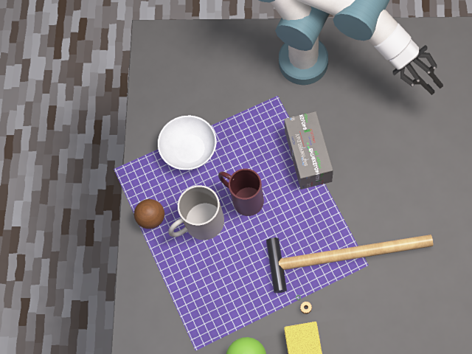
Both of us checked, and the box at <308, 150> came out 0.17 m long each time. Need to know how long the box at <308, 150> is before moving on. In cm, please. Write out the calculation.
Real size ≈ 17.0 cm (as stated)
No estimate is needed, so the answer is 17.0 cm.
